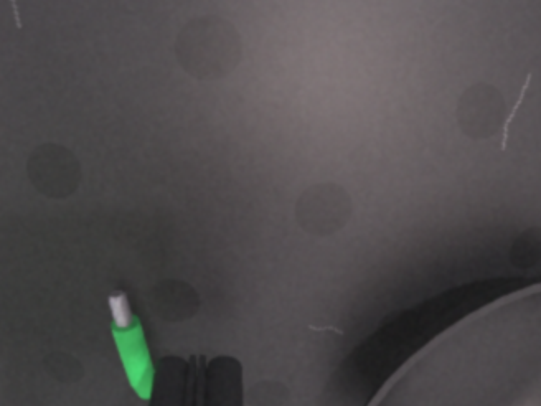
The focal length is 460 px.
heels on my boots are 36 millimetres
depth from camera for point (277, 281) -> Relative to the camera, point (277, 281) sits at a depth of 133 millimetres.
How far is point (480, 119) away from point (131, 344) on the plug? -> The distance from point (131, 344) on the plug to point (480, 119) is 120 millimetres.
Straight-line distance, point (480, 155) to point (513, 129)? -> The distance from point (480, 155) to point (513, 129) is 13 millimetres.
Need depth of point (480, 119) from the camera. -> In camera coordinates, point (480, 119) has a depth of 117 millimetres.
